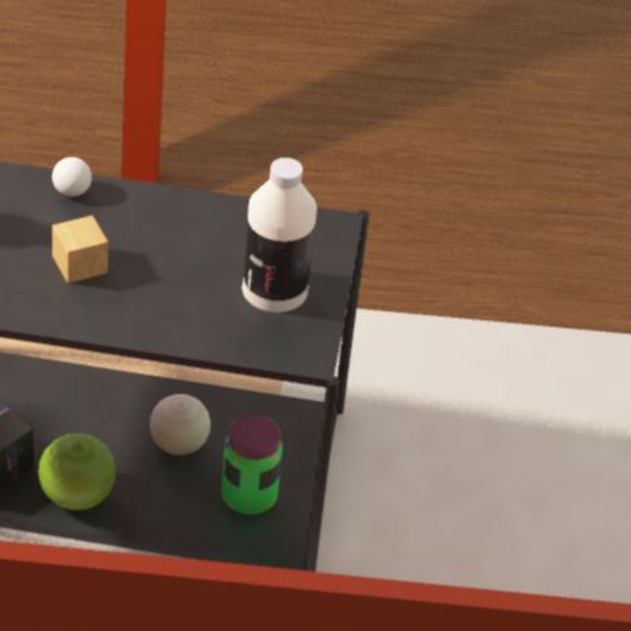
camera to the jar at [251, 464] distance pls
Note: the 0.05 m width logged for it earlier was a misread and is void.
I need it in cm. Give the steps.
Actual size: about 5.9 cm
Endpoints: (223, 461), (278, 466)
Size in pixels = sqrt((278 - 223)^2 + (466 - 461)^2) = 55 px
Focal length: about 2270 px
Distance from the camera = focal length * actual size / size in pixels = 2270 * 5.9 / 55 = 243.5 cm
